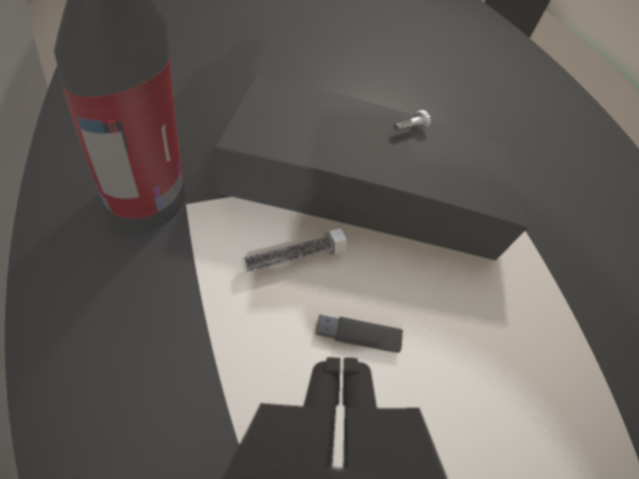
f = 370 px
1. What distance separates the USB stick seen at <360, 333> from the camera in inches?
around 8.3 in
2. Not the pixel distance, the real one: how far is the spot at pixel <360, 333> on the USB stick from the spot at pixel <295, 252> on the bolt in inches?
around 2.5 in
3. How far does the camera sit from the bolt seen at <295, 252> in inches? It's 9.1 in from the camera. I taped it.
9.1 in
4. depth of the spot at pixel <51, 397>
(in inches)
around 6.4 in
